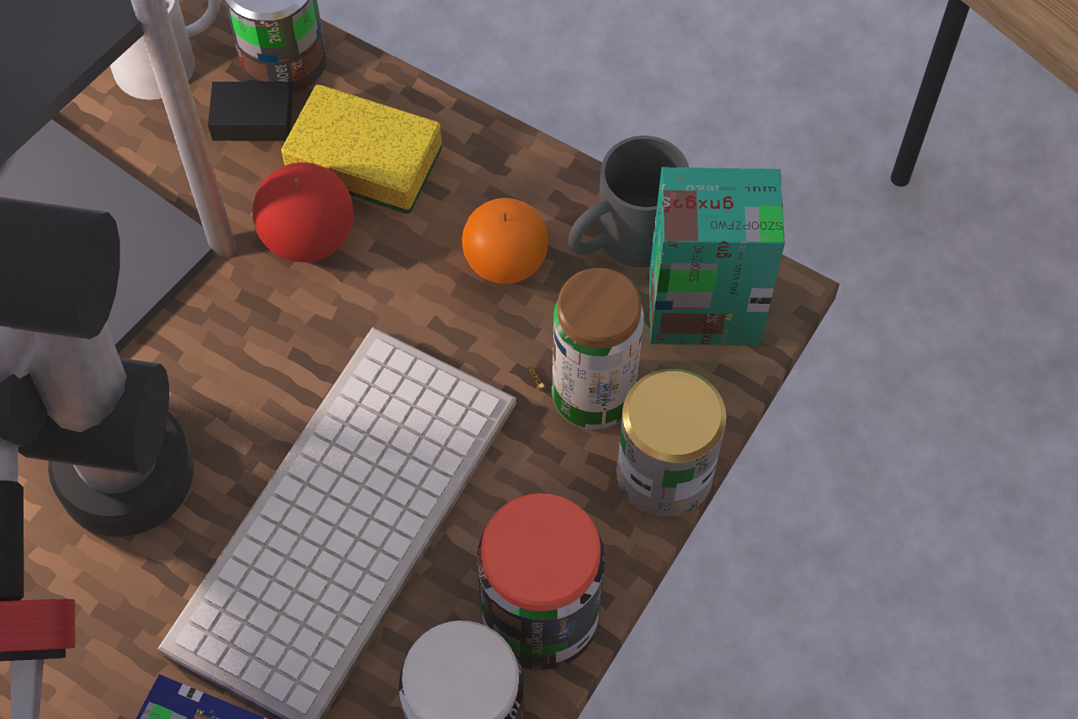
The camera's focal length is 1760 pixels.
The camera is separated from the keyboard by 1.31 m.
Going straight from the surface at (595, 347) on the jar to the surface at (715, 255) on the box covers 0.11 m.
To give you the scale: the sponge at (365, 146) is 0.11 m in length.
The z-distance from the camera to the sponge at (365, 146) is 1.34 m.
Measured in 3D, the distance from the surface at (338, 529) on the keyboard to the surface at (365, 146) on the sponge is 0.31 m.
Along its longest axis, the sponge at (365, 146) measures 0.11 m.
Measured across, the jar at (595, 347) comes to 0.06 m.
